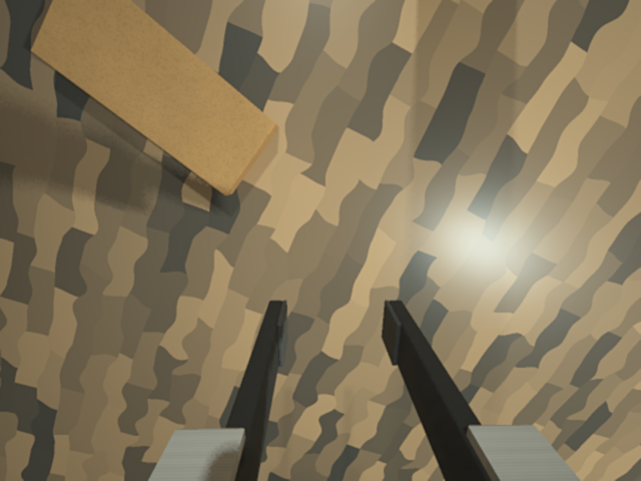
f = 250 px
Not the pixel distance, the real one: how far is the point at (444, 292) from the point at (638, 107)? 9.8 in
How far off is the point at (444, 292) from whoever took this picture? 11.2 in
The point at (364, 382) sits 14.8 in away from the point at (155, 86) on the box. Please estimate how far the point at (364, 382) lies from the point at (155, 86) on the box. 14.8 in
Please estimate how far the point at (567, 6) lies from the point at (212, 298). 16.8 in
